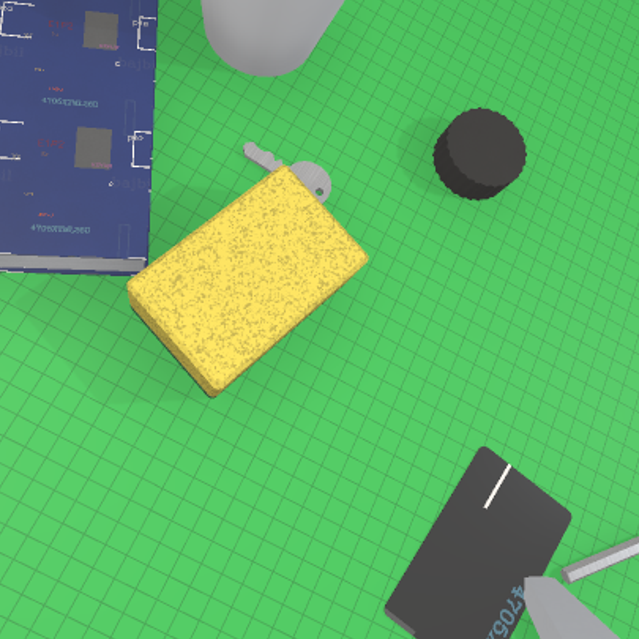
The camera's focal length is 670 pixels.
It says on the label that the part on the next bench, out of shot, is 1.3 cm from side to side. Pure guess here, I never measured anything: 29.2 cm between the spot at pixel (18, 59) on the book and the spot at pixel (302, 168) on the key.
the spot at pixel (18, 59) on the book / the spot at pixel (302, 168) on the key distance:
13.2 cm.
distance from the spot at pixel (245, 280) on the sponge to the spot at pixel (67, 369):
8.5 cm.
